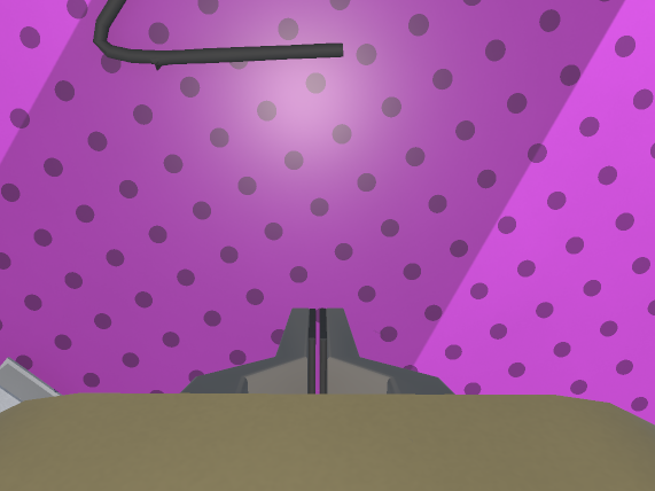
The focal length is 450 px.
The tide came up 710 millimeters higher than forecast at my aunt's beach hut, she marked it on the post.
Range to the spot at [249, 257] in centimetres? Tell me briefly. The depth at the spot at [249, 257] is 17.4 cm.
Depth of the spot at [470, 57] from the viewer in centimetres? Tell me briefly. The spot at [470, 57] is at a depth of 15.5 cm.
